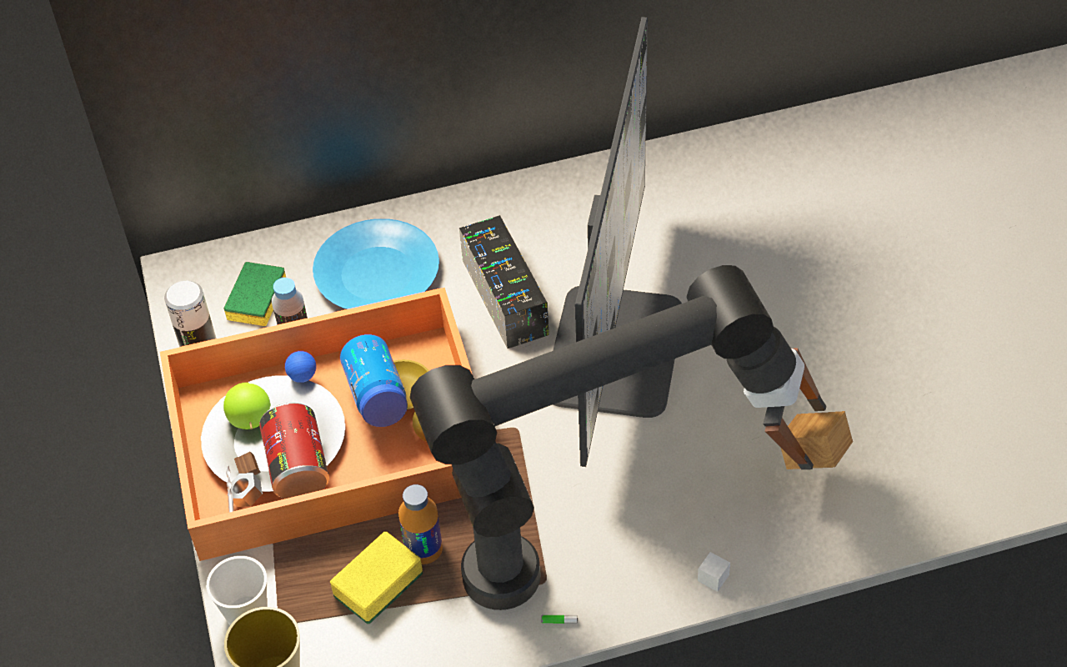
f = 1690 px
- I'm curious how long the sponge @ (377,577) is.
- 0.3 ft.
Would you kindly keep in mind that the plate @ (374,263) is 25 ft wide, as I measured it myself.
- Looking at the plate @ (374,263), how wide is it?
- About 0.6 ft, going by the photo. Is 25 ft a typo?
